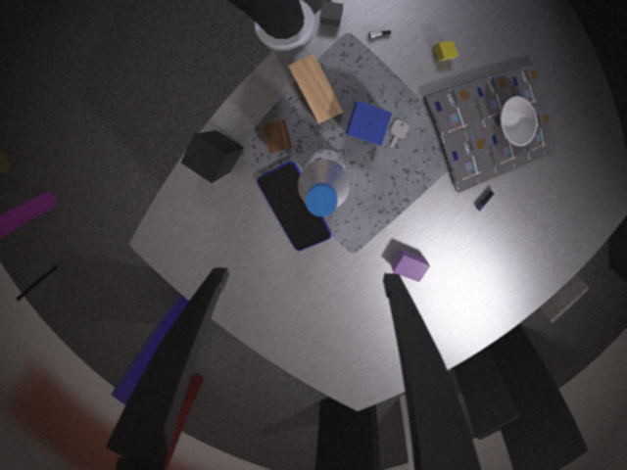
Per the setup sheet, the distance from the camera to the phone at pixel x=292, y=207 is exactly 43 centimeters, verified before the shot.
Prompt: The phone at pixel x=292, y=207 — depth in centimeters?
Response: 43

